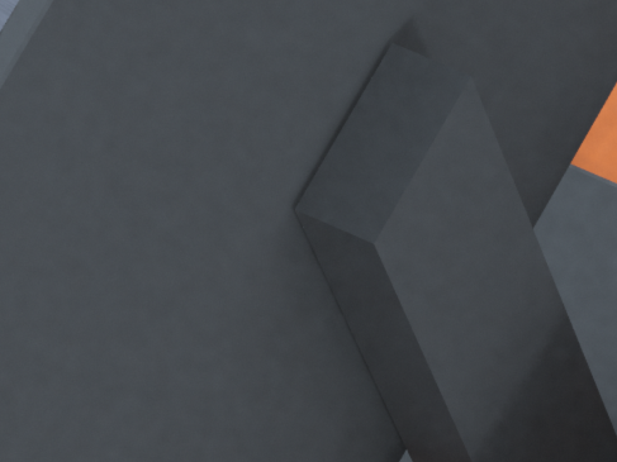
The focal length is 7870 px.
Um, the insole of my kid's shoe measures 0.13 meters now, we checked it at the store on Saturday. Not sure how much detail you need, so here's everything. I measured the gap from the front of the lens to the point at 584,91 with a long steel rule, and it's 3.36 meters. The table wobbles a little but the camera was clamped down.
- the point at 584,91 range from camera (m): 3.36
